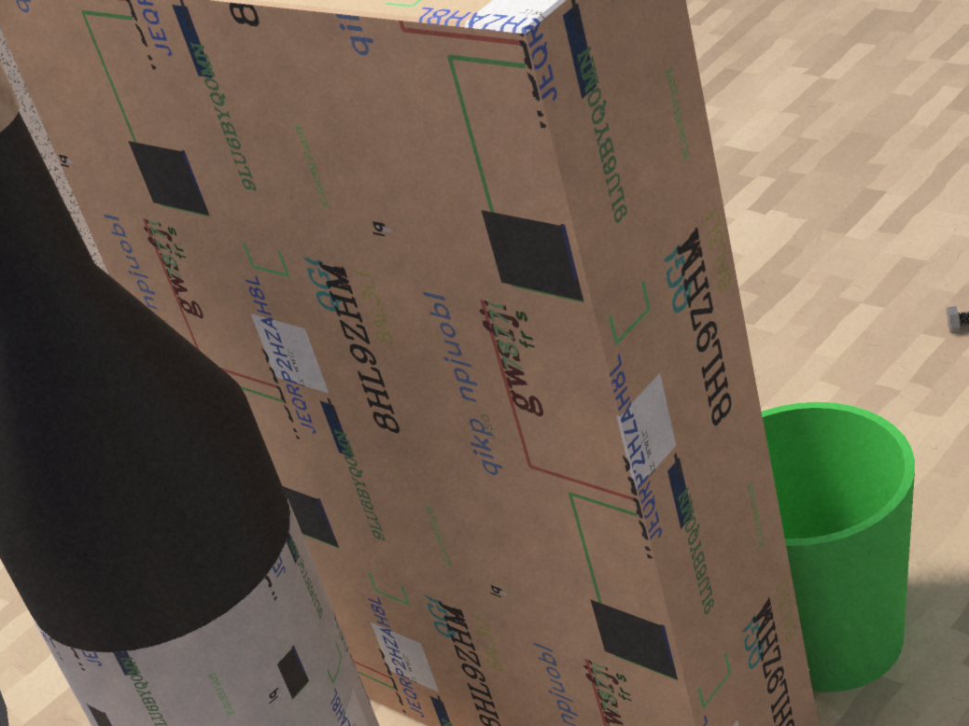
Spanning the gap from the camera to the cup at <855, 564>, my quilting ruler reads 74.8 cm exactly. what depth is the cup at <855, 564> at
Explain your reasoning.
Depth ≈ 74.8 cm (your figure)
There's nothing to calculate: the depth is 74.8 cm.
